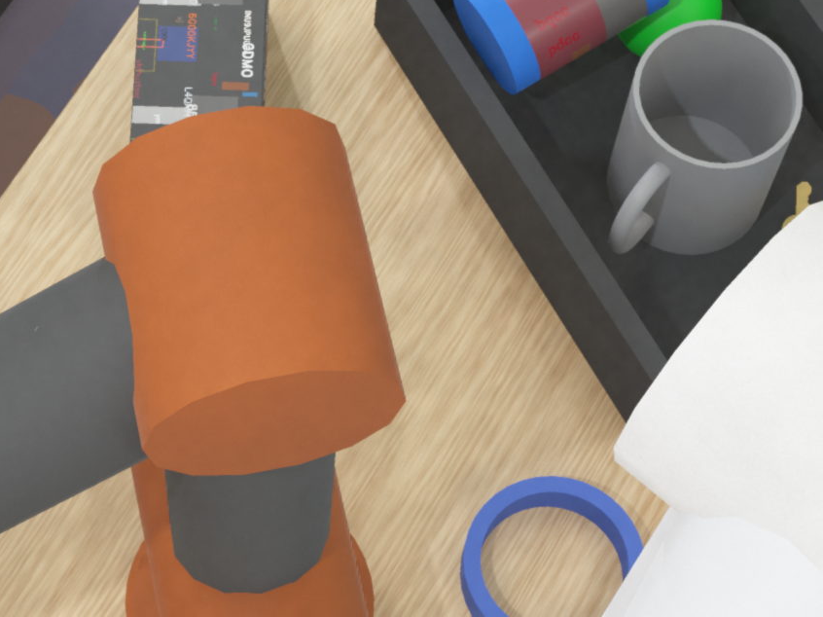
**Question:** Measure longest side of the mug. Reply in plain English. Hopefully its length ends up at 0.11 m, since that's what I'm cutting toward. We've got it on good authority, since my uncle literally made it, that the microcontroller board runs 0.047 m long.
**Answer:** About 0.13 m, I think.

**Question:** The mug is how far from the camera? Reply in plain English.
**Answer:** The camera is 1.43 m from the mug.

